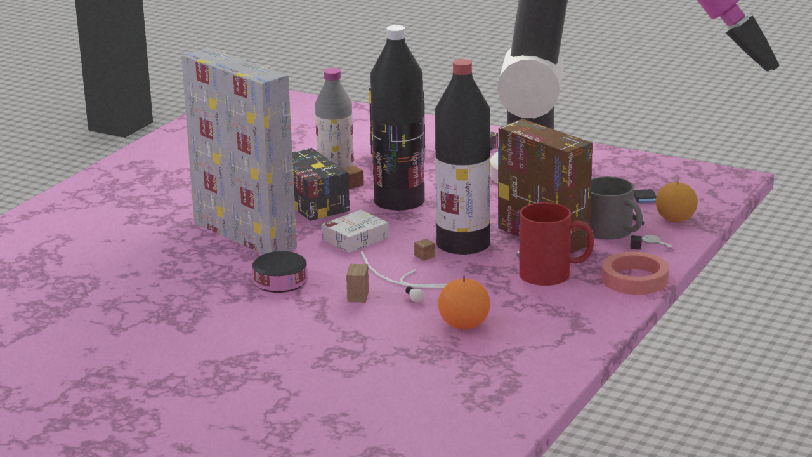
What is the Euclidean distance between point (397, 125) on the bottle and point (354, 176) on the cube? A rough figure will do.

0.2 m

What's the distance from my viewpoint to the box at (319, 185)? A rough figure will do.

2.9 m

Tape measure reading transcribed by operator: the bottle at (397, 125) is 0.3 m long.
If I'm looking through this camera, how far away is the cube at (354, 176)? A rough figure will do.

2.8 m

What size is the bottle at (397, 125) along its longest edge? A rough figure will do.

0.3 m

